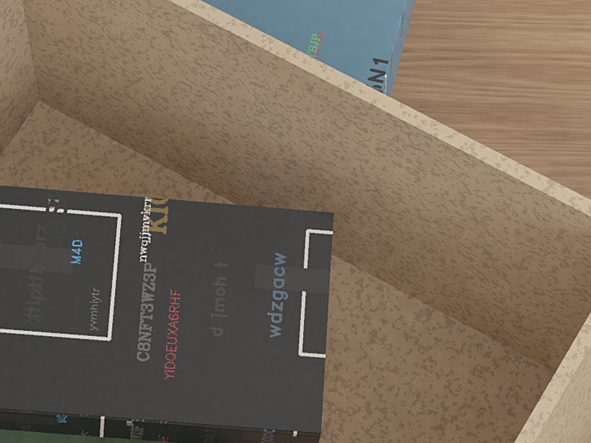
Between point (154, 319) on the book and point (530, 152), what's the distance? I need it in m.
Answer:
0.32
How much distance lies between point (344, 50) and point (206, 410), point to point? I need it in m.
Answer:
0.29
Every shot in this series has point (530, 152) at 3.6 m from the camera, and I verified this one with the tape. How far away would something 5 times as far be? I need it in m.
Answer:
18
